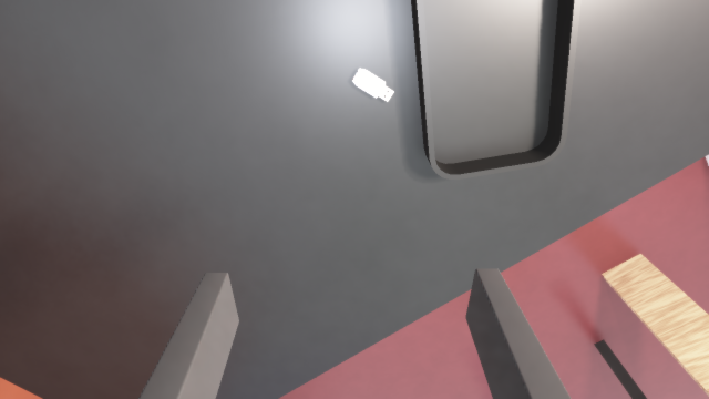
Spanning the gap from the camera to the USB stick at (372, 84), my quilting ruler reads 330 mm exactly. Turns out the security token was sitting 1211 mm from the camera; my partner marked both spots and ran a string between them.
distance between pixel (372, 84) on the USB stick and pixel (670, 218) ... 1518 mm
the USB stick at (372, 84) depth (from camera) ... 330 mm
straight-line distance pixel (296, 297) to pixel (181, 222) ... 153 mm
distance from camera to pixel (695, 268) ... 1480 mm
